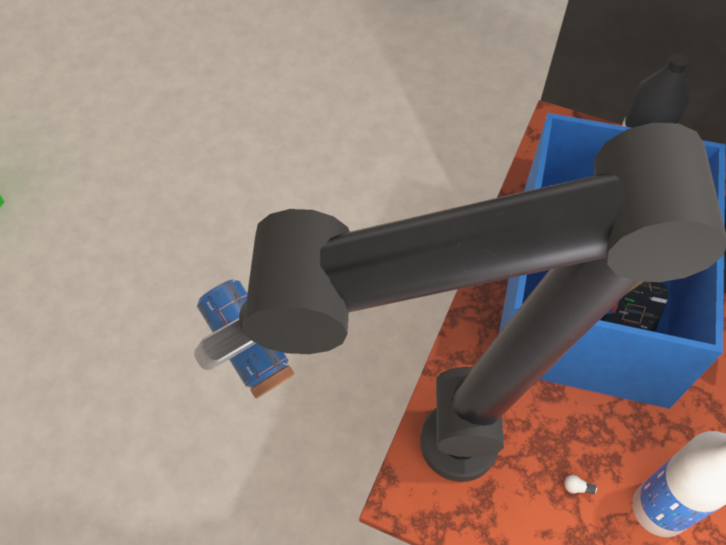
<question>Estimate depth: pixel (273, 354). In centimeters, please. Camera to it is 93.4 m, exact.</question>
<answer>93.4 m can't be right. It looks like about 93.4 centimetres.</answer>
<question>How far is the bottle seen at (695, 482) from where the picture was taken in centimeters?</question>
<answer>100.3 centimetres</answer>
